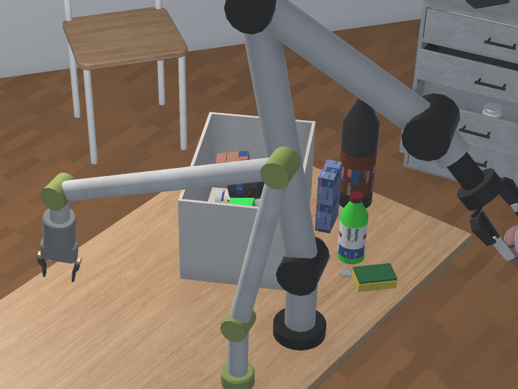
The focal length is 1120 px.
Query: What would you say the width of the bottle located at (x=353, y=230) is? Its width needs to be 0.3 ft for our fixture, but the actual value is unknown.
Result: 0.2 ft
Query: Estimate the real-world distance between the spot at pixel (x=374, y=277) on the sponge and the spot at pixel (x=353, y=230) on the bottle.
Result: 0.4 ft
